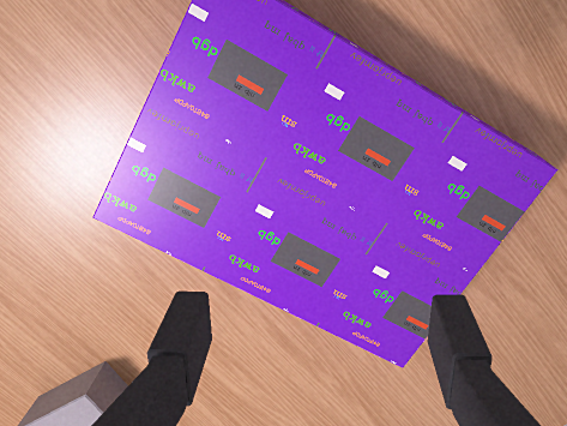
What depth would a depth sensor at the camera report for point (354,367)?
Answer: 36.6 cm
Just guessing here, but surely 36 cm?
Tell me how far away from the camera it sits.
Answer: 36.6 cm
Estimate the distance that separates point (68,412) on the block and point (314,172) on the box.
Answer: 23.4 cm
